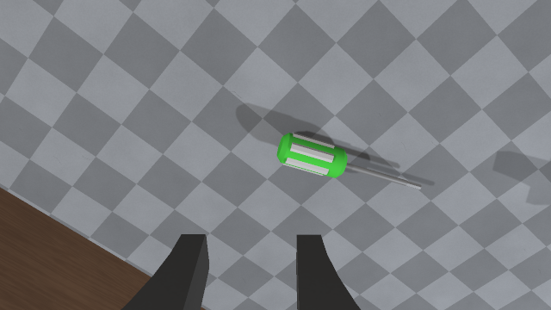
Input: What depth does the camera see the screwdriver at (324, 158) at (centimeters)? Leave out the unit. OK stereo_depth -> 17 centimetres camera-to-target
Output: 17
